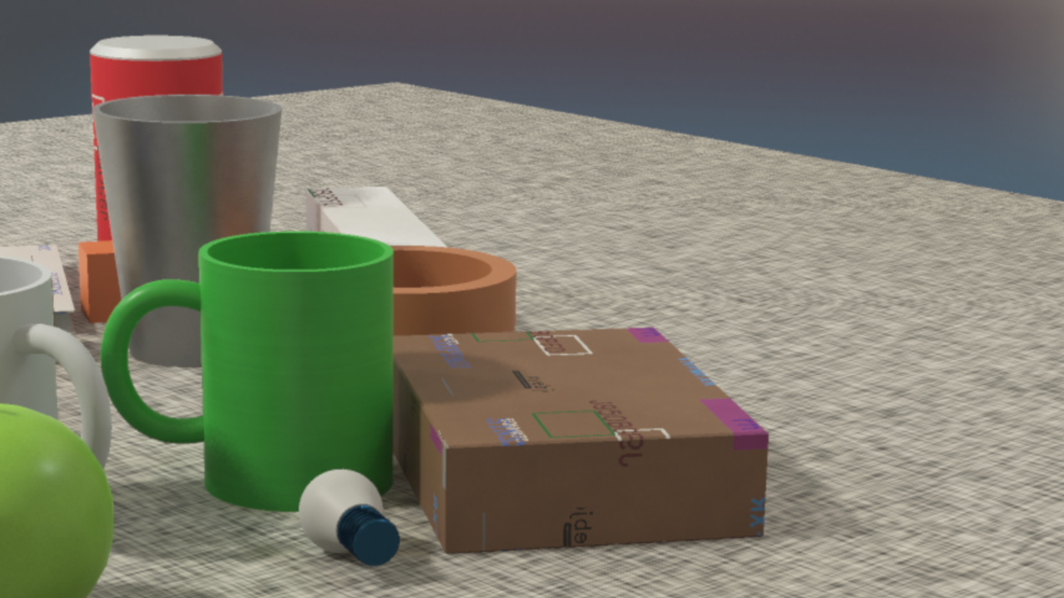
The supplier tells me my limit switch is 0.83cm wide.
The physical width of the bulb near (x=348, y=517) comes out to 2.8cm.
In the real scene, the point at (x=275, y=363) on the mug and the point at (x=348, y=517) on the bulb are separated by 7.9cm, point to point.
